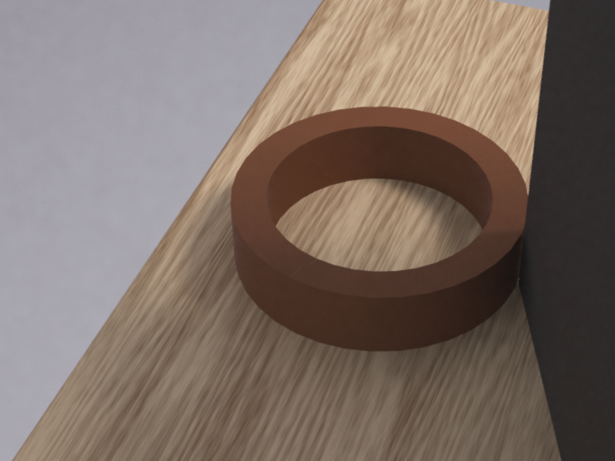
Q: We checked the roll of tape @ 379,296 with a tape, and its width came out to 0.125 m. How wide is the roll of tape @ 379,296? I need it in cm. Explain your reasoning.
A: Real span = 12.5 cm (given)
So the width is 12.5 cm.
